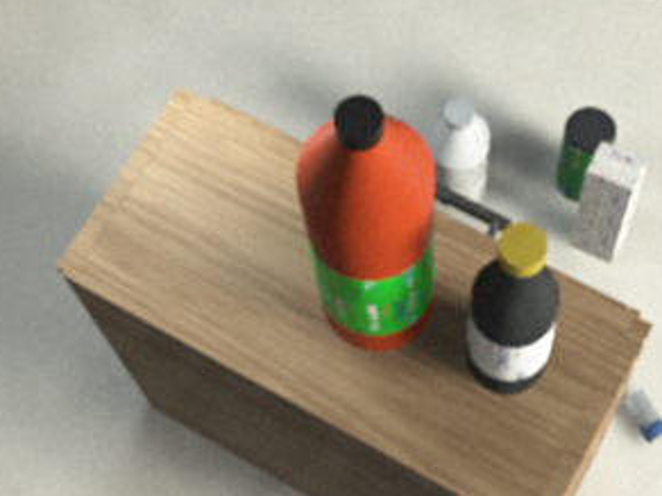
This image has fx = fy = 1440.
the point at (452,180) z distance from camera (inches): 59.6
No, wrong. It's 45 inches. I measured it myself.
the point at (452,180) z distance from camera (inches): 45
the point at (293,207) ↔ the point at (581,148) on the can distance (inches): 12.4
